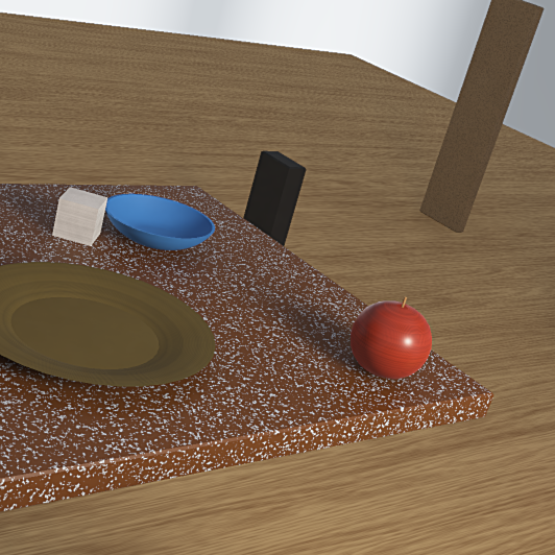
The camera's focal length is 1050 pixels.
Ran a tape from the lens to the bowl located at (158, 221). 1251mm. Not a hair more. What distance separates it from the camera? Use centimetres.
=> Based on your figure, 125.1 centimetres.
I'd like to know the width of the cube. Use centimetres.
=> 5 centimetres
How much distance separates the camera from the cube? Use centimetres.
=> Depth: 113.9 centimetres.
